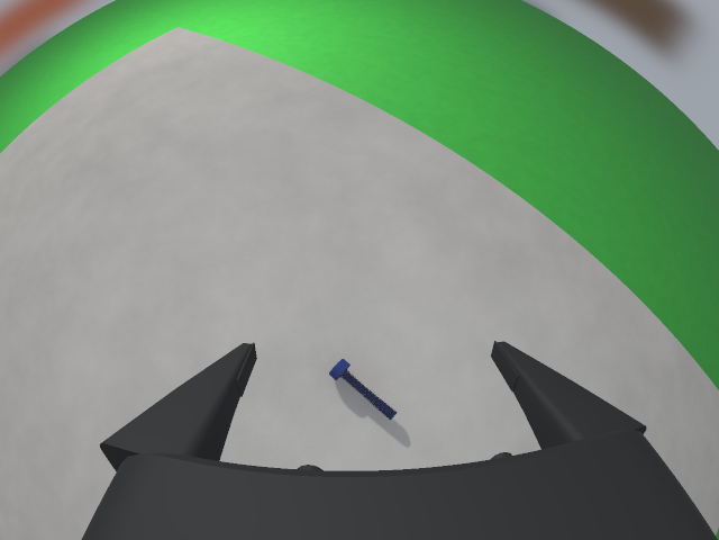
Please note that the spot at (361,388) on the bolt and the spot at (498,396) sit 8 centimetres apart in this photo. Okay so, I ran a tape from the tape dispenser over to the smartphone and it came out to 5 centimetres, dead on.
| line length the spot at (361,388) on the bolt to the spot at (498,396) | 8 centimetres |
